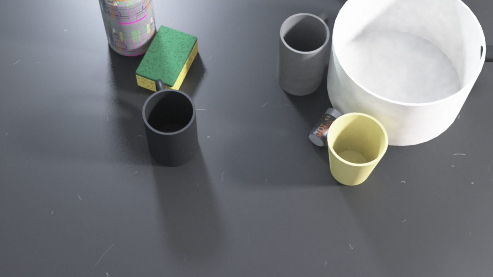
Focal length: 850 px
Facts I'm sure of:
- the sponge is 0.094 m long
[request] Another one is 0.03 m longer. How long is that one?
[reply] 0.124 m
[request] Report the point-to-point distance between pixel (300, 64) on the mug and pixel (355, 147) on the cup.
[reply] roughly 0.135 m
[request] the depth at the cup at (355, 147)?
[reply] roughly 1.154 m
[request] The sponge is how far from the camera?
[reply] roughly 1.191 m
